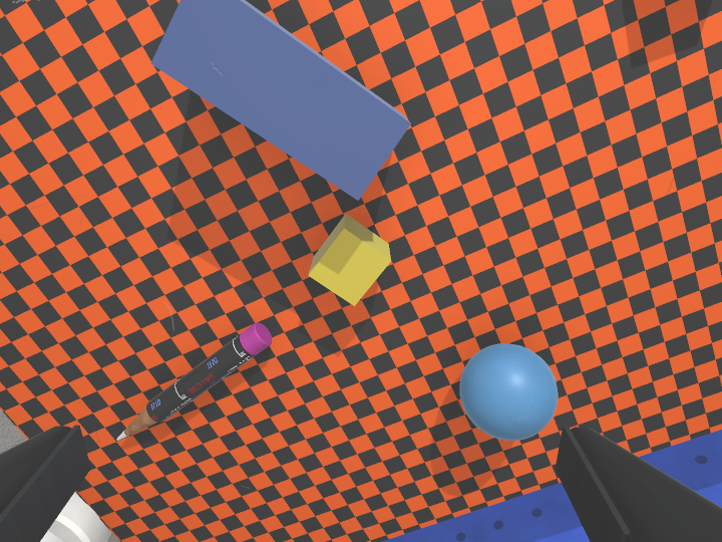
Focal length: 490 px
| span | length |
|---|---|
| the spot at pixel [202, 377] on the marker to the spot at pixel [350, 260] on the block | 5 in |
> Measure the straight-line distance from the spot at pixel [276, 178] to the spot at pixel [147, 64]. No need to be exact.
3 in
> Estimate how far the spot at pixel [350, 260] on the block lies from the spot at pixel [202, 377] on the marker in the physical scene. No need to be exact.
5 in
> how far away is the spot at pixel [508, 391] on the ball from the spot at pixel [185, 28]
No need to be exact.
9 in
